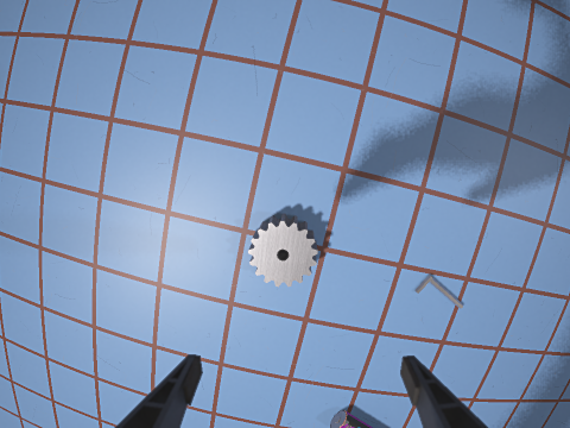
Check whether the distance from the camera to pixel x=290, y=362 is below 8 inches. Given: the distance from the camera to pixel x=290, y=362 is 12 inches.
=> nope
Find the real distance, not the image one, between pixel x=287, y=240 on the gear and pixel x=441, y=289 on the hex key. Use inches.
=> 5
